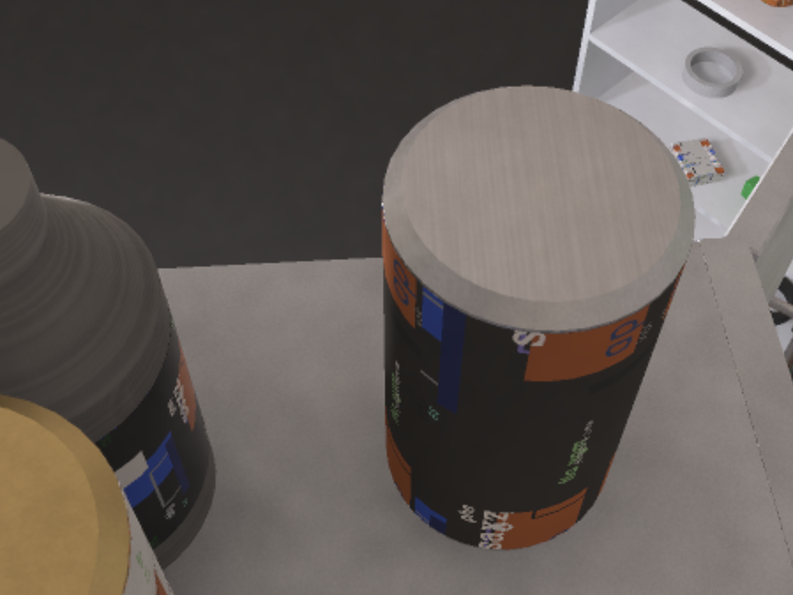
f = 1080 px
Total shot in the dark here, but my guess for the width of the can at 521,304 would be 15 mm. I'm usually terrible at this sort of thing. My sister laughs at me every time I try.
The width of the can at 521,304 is 62 mm.
